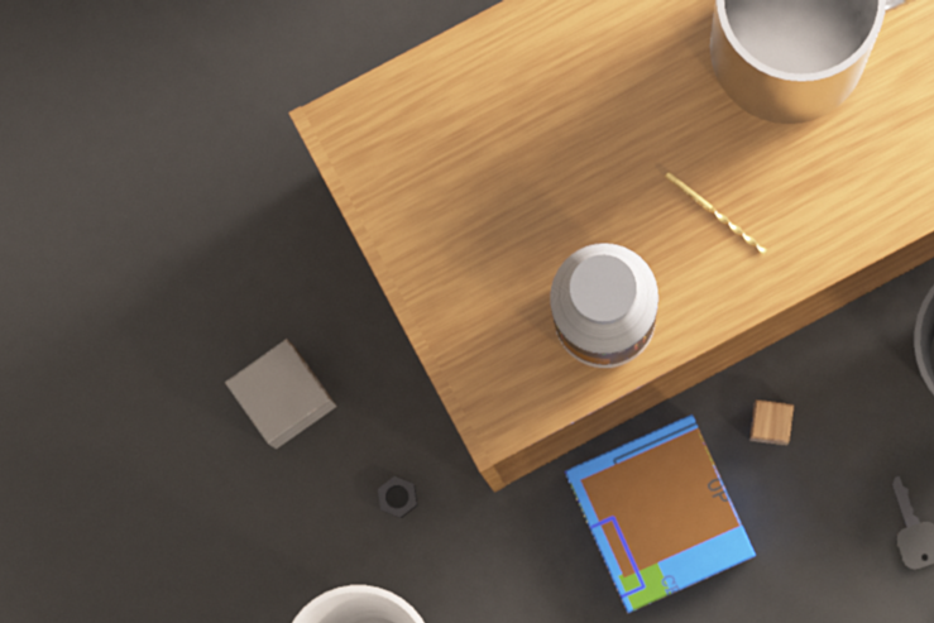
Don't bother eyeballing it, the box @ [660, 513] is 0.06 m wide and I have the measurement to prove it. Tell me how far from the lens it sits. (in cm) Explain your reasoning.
Physical span ≈ 6.0 cm (as stated)
Edges: (597, 541), (723, 486)
Span in pixels = √((723 − 597)² + (541 − 486)²) = 137 px
Focal length ≈ 3080 px
Depth = focal length × physical span ÷ span in pixels = 3080 × 6.0 ÷ 137 = 134.9 cm
